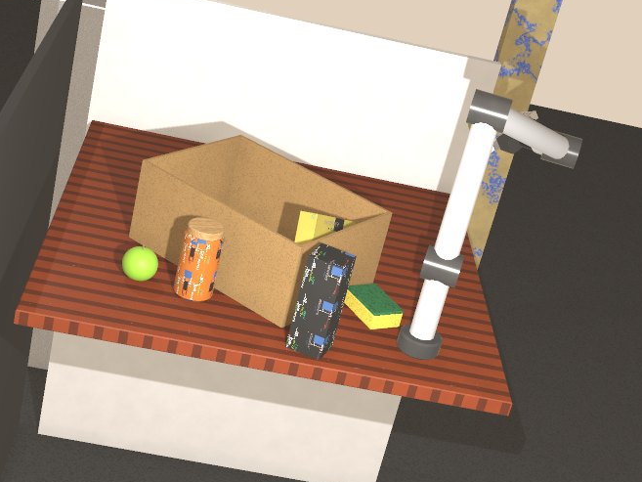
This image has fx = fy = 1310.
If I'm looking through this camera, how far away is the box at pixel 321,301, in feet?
7.6
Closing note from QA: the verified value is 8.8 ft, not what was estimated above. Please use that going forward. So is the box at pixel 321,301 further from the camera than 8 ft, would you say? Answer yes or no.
yes
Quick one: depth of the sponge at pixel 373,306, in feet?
9.5
